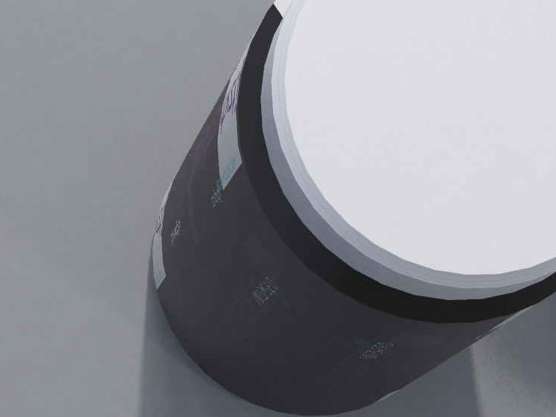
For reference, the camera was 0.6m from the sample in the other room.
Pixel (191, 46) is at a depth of 0.546m.
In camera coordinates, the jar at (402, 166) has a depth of 0.387m.
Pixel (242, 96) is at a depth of 0.405m.
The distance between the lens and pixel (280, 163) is 0.391m.
